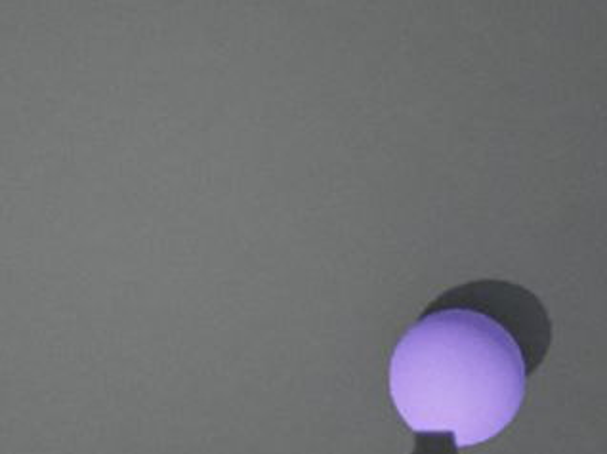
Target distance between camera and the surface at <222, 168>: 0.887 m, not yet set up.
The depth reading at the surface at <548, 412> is 0.246 m.
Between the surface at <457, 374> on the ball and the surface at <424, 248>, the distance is 0.049 m.
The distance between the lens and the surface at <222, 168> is 0.236 m.
